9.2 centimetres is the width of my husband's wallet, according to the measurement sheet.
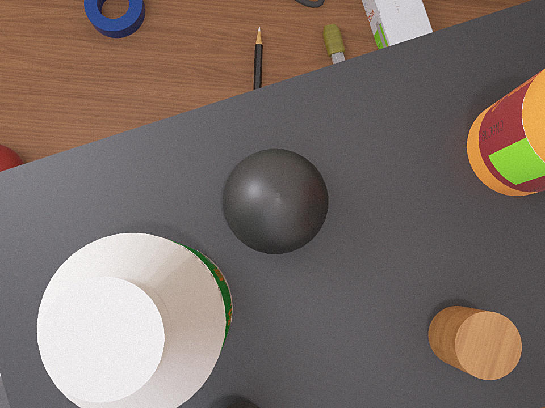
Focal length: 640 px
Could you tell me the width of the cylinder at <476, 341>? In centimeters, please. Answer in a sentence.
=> The cylinder at <476, 341> measures 2.4 centimetres across.
